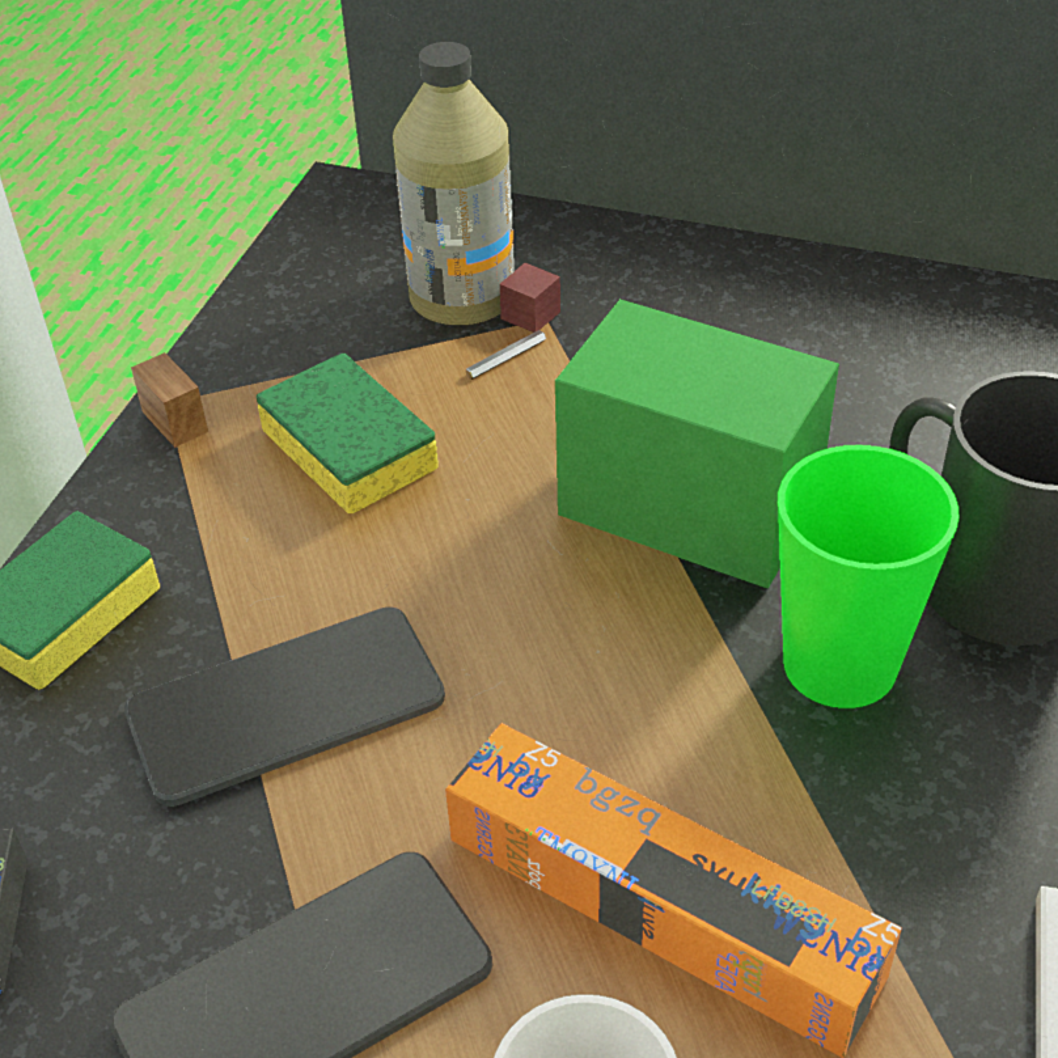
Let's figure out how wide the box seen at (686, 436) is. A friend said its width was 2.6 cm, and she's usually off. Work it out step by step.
Distance from the camera ≈ 80.1 cm
Edge pixels: (556, 389), (788, 471)
Size in the image = √((788 - 556)² + (471 - 389)²) = 246 px
Focal length ≈ 1570 px
True size = distance from the camera × size in the image / focal length = 80.1 × 246 / 1570 = 12.6 cm
